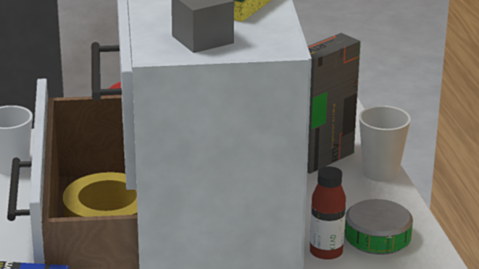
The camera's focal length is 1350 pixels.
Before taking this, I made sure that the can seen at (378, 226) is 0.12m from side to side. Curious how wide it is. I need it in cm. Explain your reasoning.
Real size ~ 12.0 cm, as given
There's nothing to calculate: the width is 12.0 cm.
